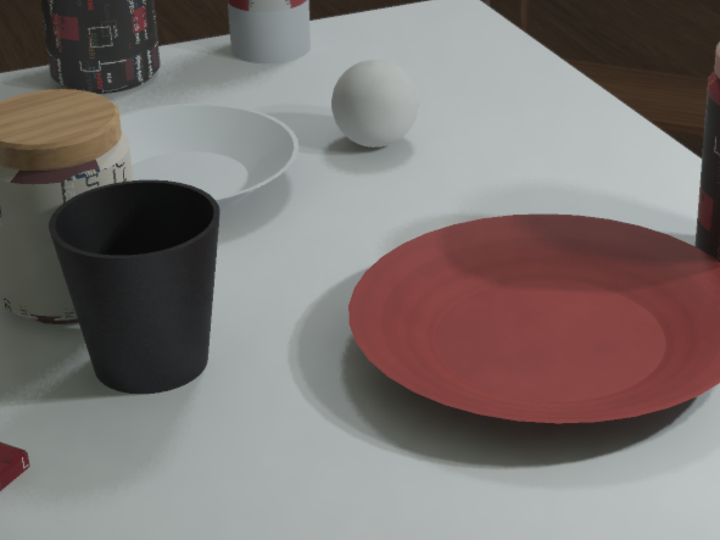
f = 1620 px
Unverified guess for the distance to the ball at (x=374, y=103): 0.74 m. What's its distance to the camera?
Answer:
1.029 m
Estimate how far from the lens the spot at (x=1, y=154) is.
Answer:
0.835 m
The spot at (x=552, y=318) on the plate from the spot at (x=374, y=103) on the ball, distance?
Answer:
0.233 m
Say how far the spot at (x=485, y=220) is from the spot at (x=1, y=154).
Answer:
0.272 m
